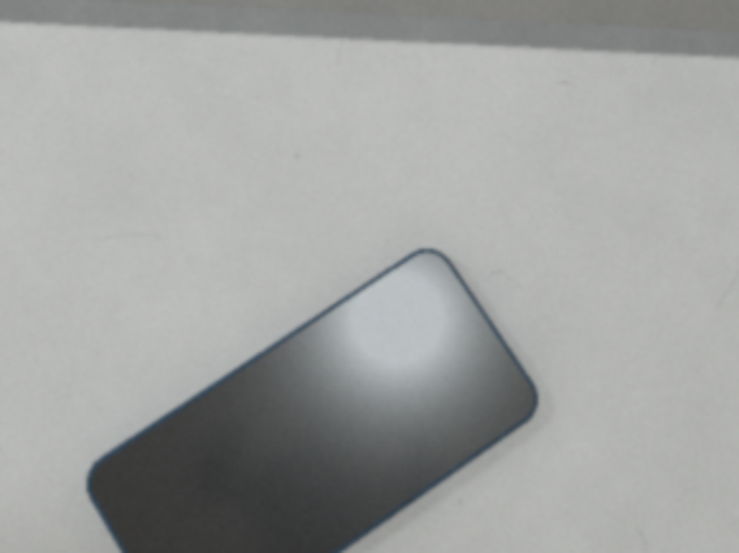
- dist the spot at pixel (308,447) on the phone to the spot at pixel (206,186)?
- 10.7cm
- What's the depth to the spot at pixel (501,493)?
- 40.7cm
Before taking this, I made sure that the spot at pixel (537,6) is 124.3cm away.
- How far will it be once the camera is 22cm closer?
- 102.3cm
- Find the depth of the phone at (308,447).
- 38.7cm
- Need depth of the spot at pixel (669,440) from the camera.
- 40.2cm
